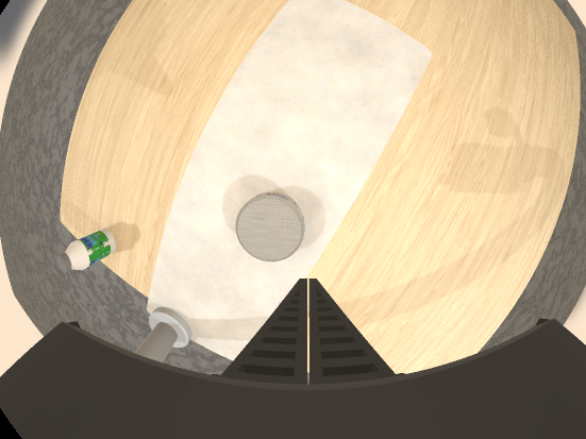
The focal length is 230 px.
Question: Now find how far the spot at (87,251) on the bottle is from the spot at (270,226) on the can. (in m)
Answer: Approximately 0.314 m.

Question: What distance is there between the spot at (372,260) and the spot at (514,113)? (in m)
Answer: Approximately 0.382 m.

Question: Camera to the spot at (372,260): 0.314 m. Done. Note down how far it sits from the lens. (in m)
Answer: 0.314 m.

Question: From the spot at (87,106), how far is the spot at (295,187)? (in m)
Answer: Approximately 0.449 m.

